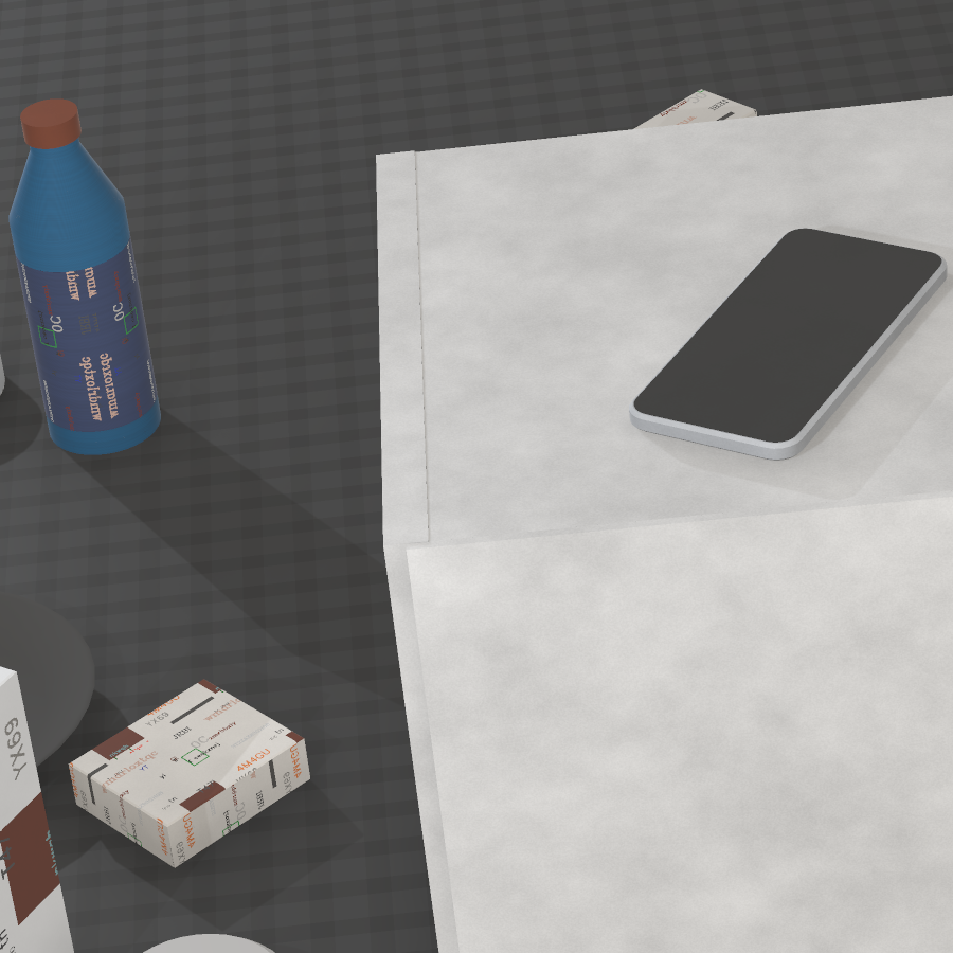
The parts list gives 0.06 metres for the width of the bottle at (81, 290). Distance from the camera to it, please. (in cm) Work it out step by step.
Physical span = 6.0 cm, as given
Opposite edges: (21, 287), (134, 265)
Apparent span = sqrt((134 - 21)^2 + (287 - 265)^2) = 115 px
Focal length ≈ 3880 px
Distance = focal length * physical span / apparent span = 3880 * 6.0 / 115 = 202.4 cm
